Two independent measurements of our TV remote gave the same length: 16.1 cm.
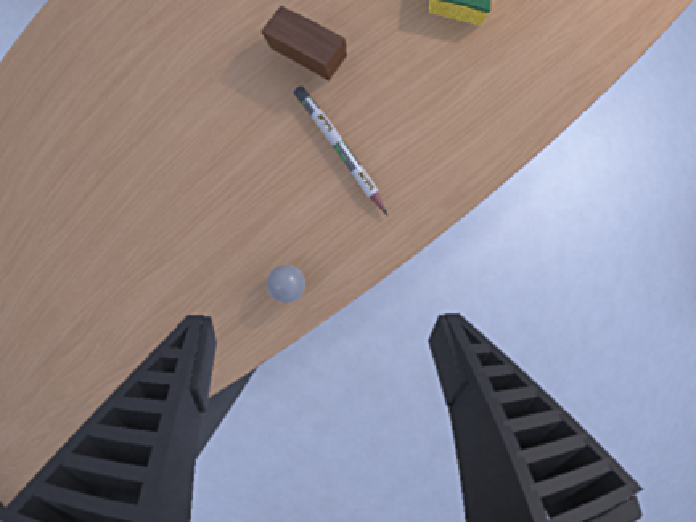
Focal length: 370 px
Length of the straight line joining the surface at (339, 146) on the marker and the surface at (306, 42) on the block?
10 cm
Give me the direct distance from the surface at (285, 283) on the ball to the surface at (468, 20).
31.7 cm
